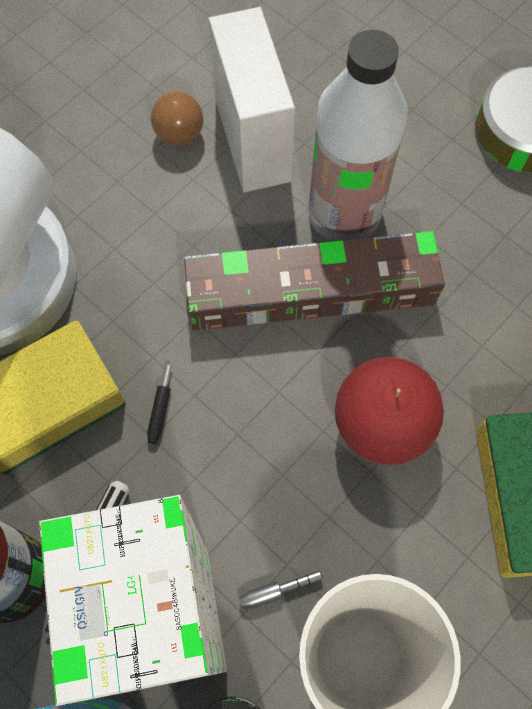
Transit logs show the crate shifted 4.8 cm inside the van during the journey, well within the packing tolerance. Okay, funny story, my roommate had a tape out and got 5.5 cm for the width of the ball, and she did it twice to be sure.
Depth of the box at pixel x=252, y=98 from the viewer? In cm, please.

76.1

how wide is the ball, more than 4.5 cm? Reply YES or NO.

YES.

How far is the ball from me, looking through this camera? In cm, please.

84.4

